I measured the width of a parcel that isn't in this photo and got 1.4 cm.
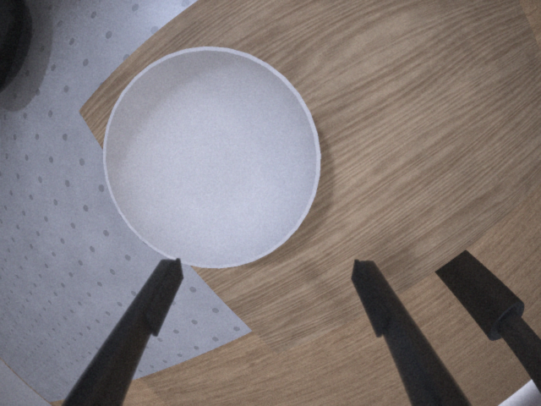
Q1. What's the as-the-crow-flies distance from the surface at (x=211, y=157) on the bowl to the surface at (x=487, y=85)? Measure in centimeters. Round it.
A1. 31 cm

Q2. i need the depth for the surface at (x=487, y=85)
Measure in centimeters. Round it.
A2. 20 cm

